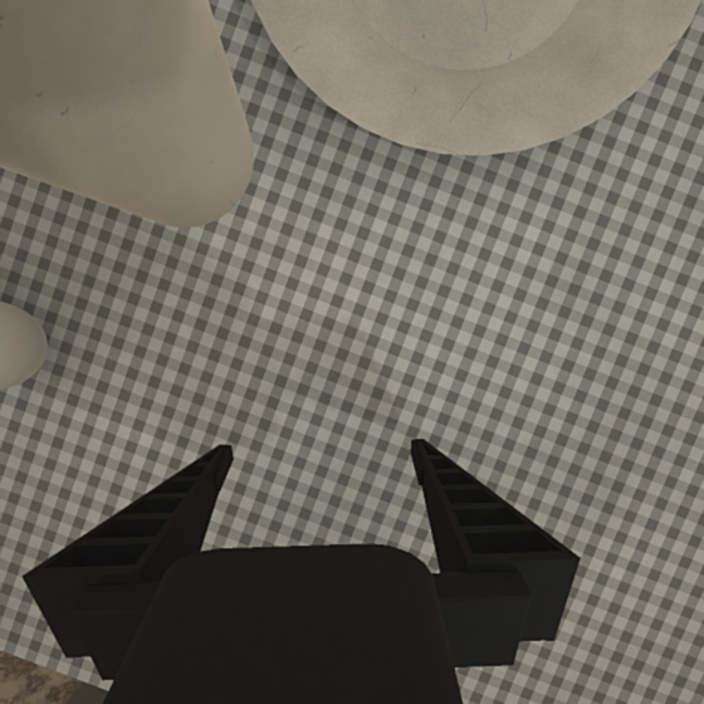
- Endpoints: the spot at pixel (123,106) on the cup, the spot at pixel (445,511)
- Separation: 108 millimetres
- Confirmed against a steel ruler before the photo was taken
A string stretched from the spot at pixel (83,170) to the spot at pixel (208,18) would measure 42 millimetres.
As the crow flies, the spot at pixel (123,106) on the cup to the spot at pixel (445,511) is 108 millimetres.
